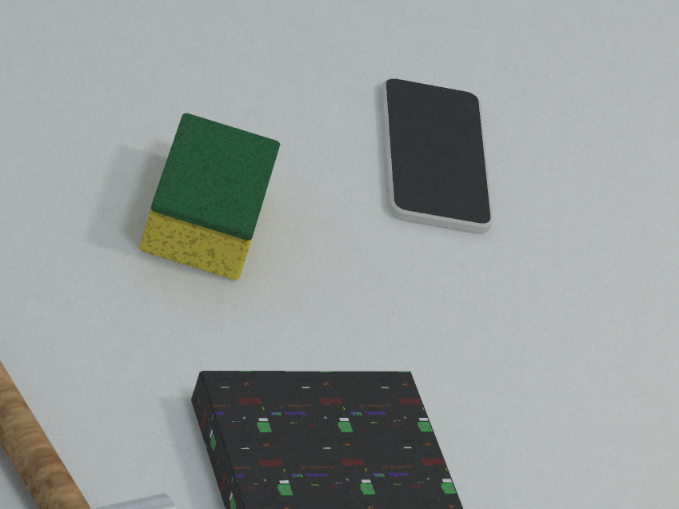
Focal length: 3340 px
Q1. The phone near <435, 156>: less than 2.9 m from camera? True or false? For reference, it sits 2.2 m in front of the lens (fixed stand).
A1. true

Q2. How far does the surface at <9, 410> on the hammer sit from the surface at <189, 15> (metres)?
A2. It comes to 0.5 m.

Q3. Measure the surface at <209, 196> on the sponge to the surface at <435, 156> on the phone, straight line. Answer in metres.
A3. I get 0.2 m.

